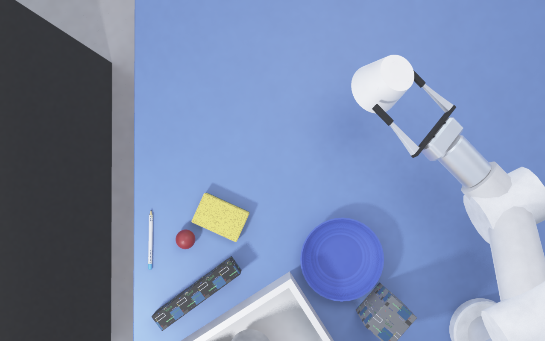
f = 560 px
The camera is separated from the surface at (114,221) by 81.5 inches.
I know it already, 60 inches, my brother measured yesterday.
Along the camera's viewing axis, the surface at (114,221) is 60 inches out.
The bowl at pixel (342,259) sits 33.3 inches from the camera.
